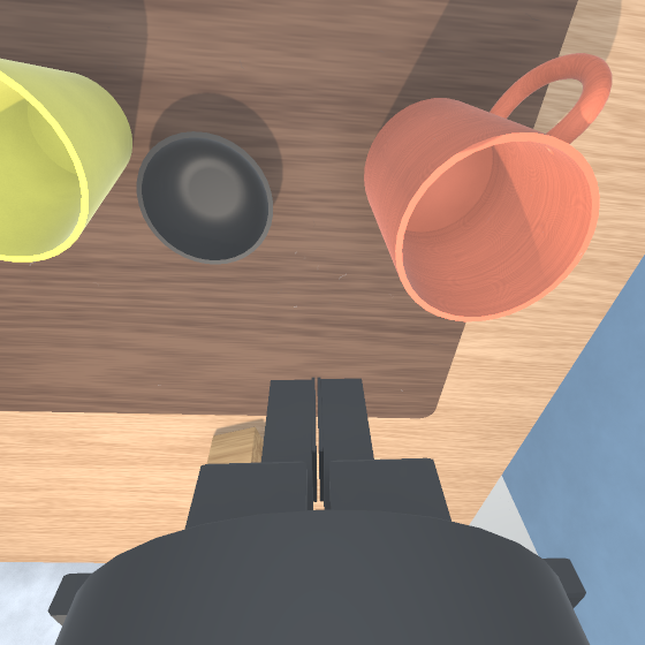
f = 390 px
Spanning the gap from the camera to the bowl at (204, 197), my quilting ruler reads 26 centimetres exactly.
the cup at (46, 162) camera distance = 23.9 centimetres
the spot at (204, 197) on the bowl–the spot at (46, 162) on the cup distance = 9.4 centimetres
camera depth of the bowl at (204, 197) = 26 centimetres
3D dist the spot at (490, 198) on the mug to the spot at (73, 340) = 34.2 centimetres
